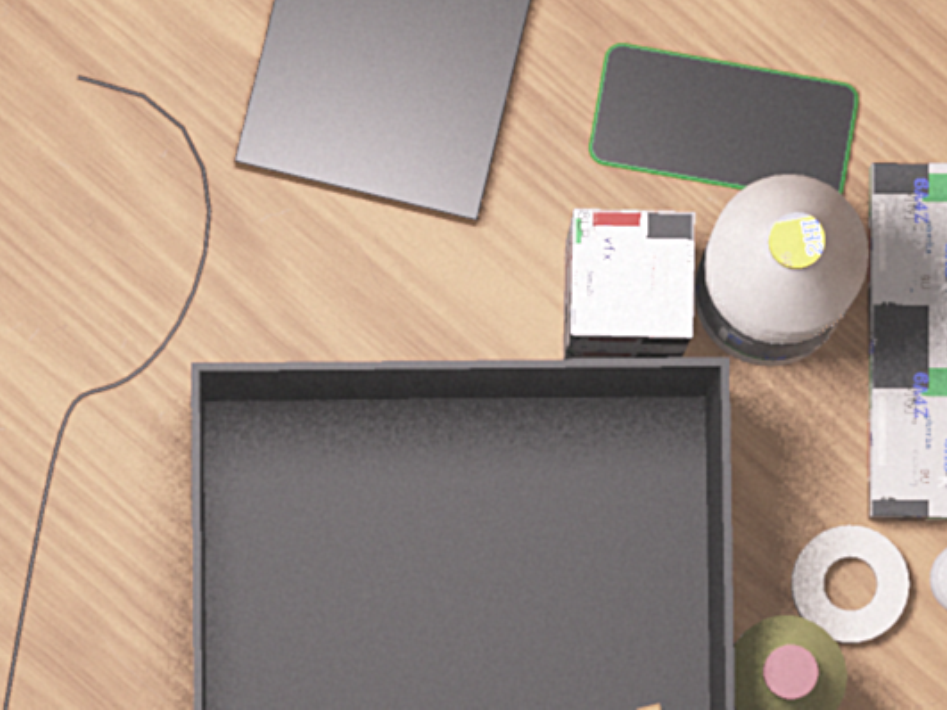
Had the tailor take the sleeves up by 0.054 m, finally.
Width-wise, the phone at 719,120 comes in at 0.07 m.
